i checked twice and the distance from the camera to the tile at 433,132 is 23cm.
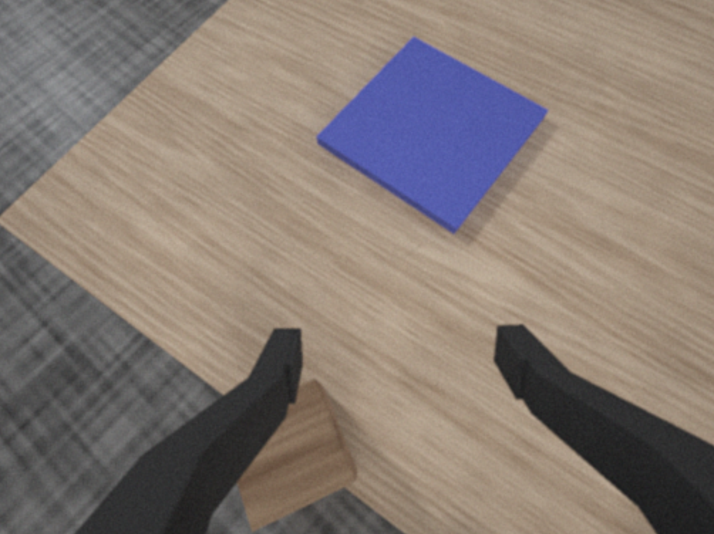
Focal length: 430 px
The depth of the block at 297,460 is 14.8cm.
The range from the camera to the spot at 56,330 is 20.5cm.
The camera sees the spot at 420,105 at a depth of 23.6cm.
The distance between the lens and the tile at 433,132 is 23cm.
